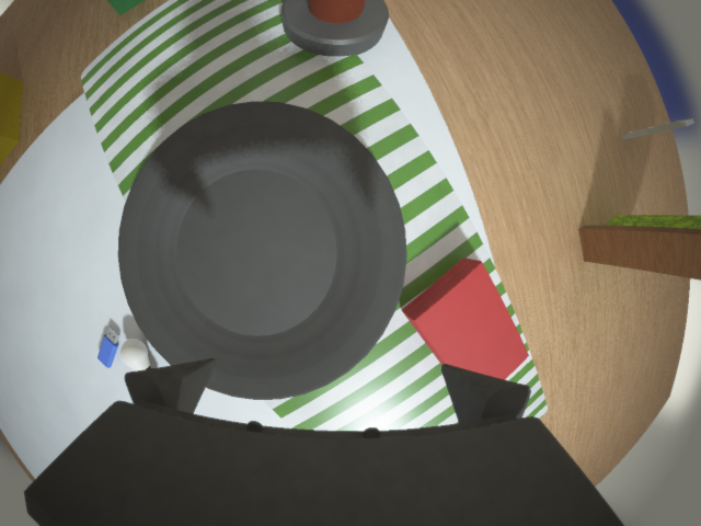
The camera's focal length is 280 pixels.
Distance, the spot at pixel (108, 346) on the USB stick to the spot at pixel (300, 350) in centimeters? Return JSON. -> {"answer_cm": 18.2}
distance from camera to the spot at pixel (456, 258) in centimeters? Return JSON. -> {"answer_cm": 21.4}
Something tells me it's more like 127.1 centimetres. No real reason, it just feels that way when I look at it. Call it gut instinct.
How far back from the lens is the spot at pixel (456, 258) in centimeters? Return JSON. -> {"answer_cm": 21.4}
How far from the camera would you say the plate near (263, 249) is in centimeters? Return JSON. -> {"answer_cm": 19.1}
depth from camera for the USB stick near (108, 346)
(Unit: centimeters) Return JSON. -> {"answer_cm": 17.7}
